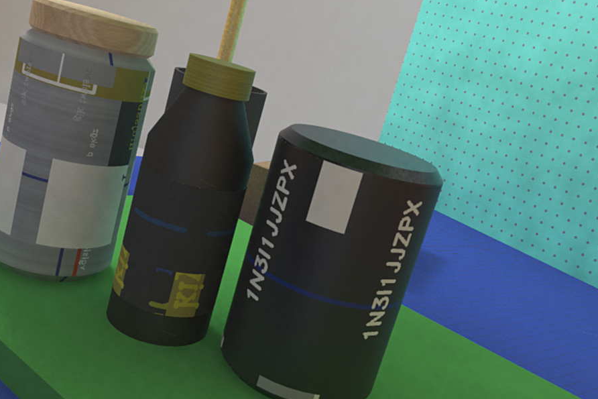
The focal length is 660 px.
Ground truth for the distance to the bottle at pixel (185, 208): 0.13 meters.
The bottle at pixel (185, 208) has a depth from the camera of 0.13 meters.
